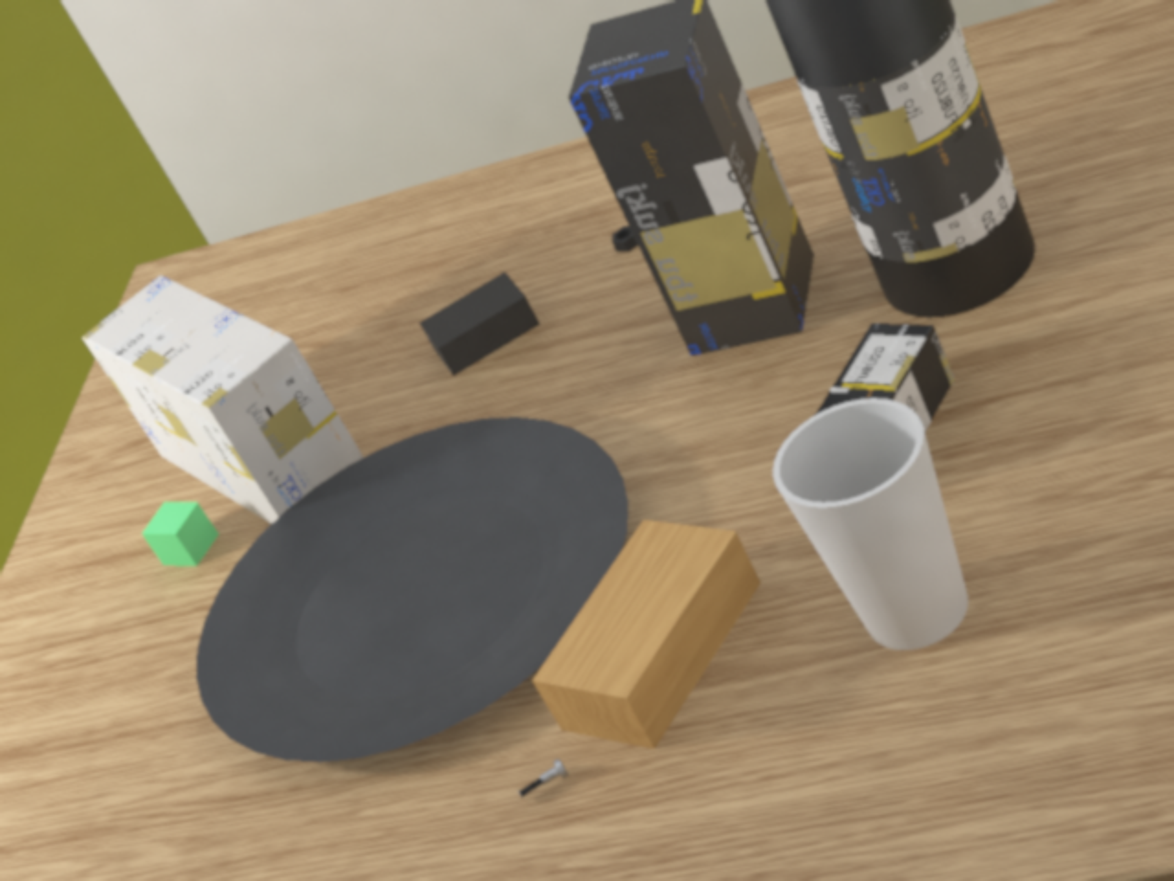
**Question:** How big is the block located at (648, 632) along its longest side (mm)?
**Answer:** 119 mm

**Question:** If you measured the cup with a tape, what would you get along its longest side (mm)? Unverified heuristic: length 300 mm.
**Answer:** 118 mm

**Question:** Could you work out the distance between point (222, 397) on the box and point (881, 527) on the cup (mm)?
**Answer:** 436 mm

